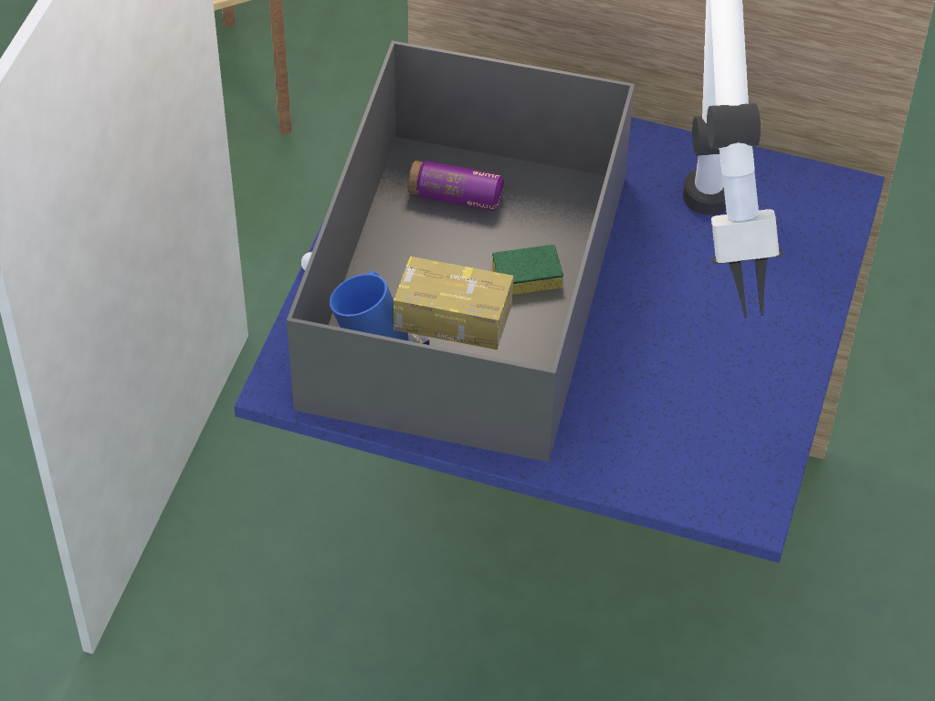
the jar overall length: 0.15m
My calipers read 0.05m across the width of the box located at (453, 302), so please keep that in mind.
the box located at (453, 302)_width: 0.05m
